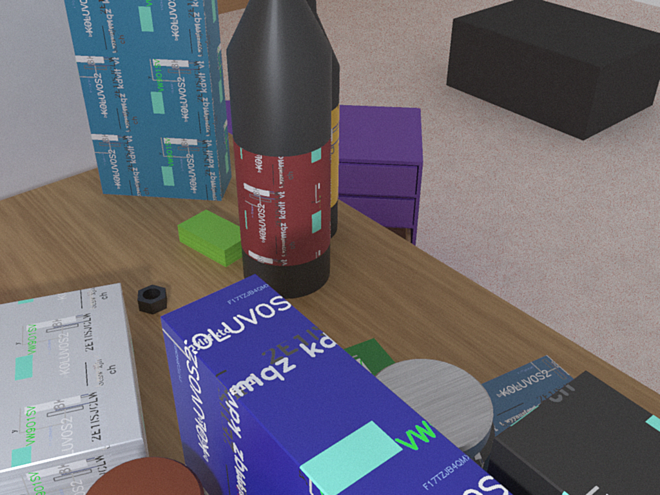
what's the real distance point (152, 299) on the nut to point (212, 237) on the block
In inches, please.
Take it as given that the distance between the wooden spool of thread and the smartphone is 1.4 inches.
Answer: 4 inches
